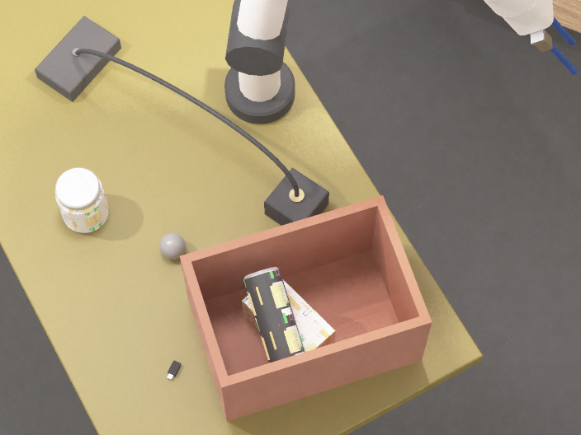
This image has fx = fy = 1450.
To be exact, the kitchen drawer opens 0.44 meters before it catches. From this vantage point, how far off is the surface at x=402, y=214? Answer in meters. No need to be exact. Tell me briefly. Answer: About 3.1 meters.
